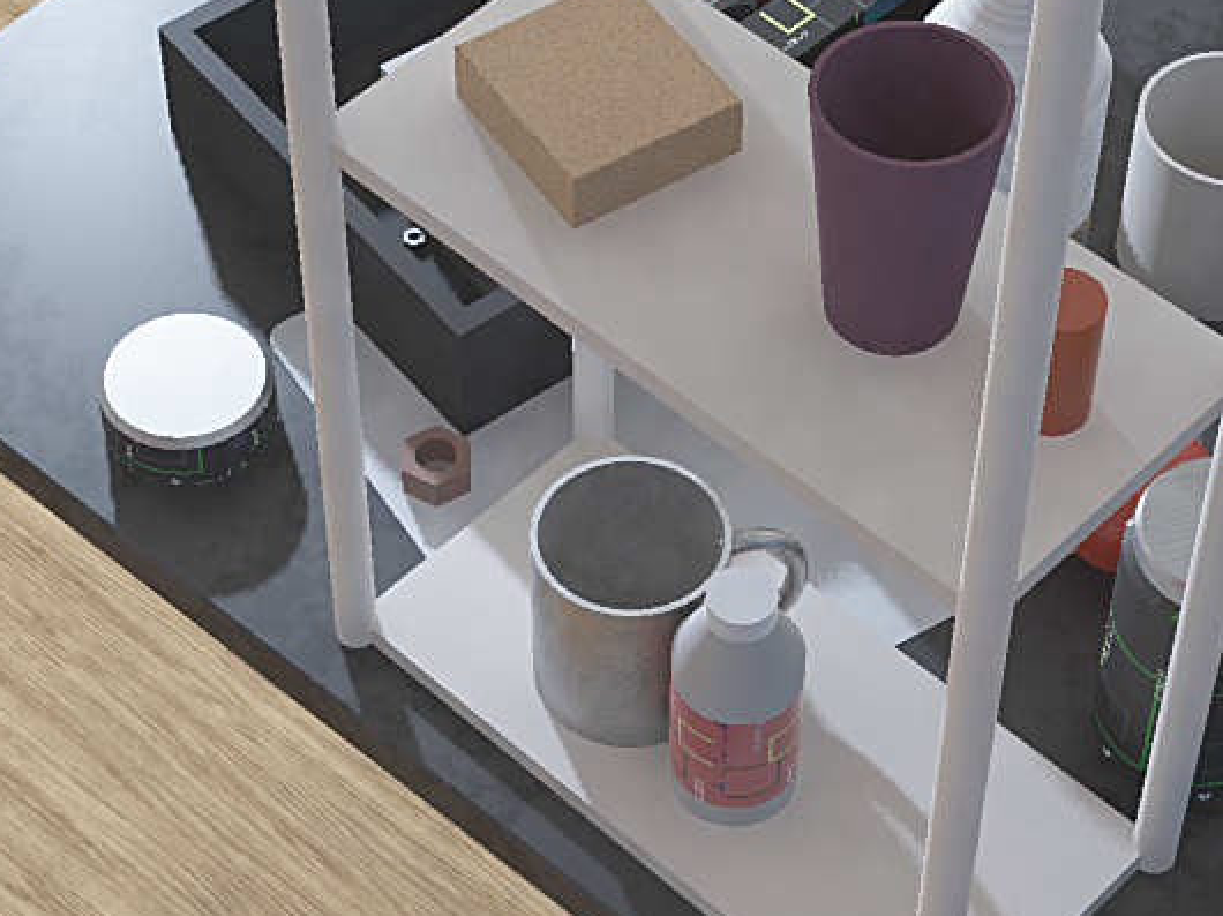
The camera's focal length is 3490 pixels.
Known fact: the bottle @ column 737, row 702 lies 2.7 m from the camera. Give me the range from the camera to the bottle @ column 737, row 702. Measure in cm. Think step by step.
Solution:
Depth = 270.0 cm (as stated)
So the depth is 270.0 cm.
